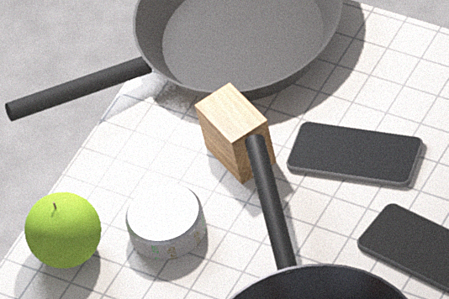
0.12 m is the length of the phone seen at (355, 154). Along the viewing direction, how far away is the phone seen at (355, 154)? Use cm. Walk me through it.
Actual size = 12.0 cm (given)
Endpoints: (292, 145), (417, 163)
Size in the image = sqrt((417 - 292)^2 + (163 - 145)^2) = 126 px
Focal length ≈ 2830 px
Depth = focal length * actual size / size in the image = 2830 * 12.0 / 126 = 269.5 cm
